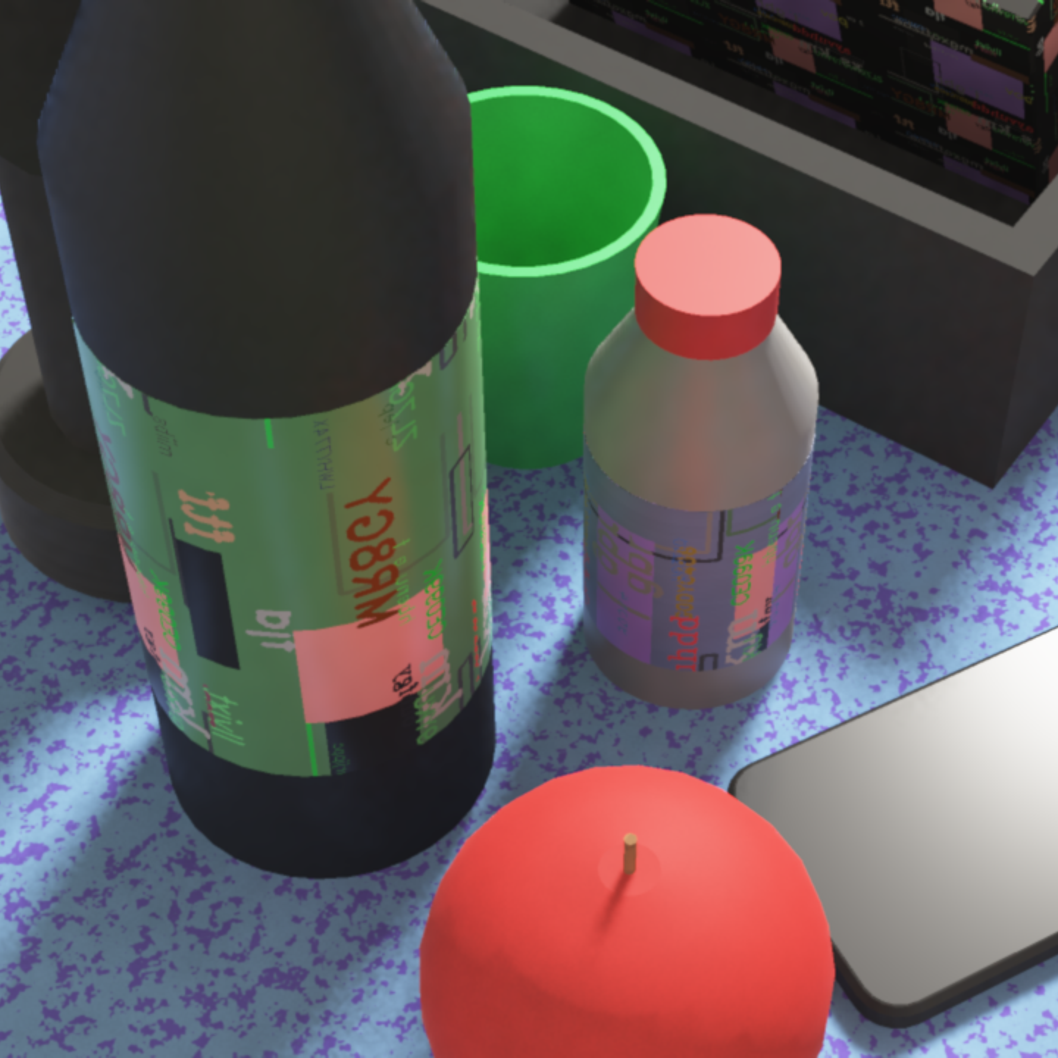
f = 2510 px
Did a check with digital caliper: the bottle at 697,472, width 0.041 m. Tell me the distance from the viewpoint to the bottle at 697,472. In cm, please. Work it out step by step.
True span ≈ 4.1 cm (from the question)
Endpoints: (584, 462), (811, 462)
Apparent span = 811 - 584 = 227 px
Distance from the camera = focal length * true span / apparent span = 2510 * 4.1 / 227 = 45.3 cm
